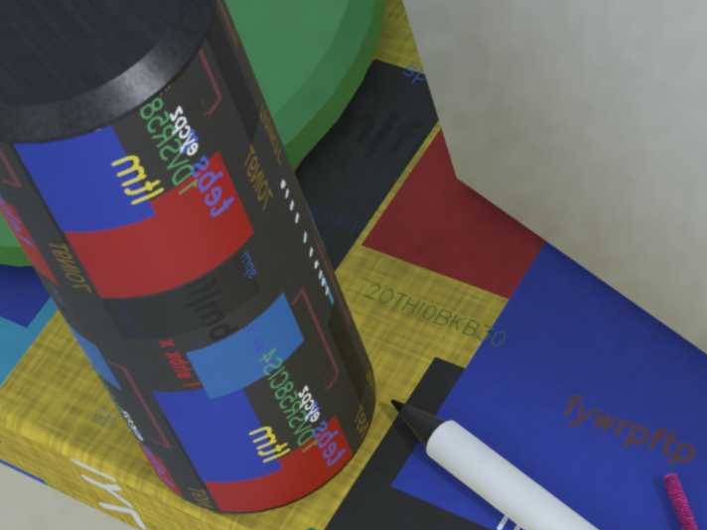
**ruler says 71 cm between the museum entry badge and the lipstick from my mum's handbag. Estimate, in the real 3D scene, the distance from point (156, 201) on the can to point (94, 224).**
1.2 cm

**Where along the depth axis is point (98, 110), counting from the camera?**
33.1 cm

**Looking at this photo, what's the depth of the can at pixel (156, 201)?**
34.9 cm

